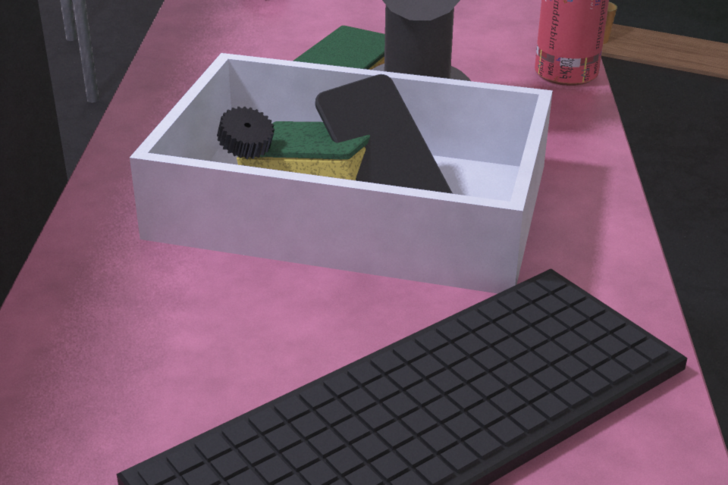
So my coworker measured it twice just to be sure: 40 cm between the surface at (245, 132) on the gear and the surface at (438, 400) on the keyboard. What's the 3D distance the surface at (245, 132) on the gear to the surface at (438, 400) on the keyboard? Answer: 40 cm
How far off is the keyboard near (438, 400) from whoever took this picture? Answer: 93.2 cm
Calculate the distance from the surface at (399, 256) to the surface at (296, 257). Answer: 11.1 cm
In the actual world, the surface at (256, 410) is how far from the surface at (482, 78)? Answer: 73.9 cm
